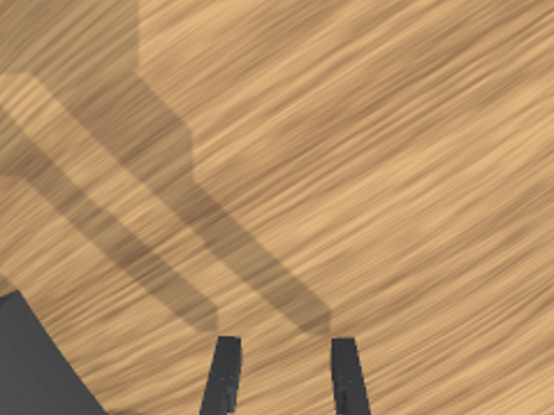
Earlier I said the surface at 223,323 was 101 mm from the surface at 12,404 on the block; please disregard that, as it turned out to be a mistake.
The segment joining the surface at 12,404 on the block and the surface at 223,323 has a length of 72 mm.
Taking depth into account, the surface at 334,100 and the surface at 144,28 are 55 mm apart.
